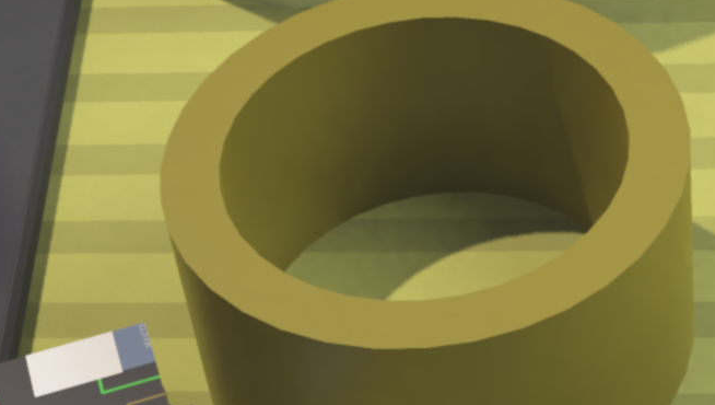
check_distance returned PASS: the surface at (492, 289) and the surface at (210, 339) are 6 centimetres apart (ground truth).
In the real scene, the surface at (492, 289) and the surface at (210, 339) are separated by 6 centimetres, point to point.
